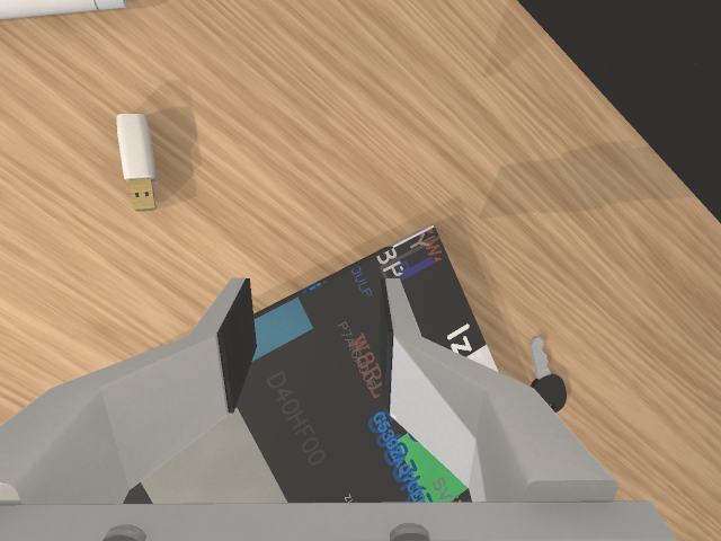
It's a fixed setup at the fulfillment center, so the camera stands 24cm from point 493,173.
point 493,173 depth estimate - 24cm
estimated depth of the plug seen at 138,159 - 17cm
